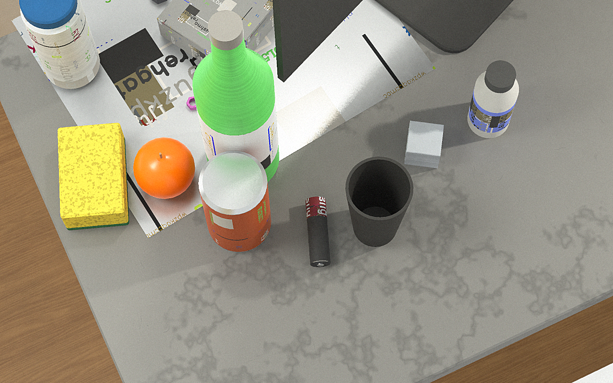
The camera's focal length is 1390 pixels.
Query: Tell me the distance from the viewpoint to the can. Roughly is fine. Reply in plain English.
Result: Depth: 4 feet.
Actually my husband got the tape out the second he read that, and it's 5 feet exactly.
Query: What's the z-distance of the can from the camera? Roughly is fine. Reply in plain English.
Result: No need to estimate: it's 5 feet.
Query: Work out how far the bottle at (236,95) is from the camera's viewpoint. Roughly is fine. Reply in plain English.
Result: It's 5 feet away.
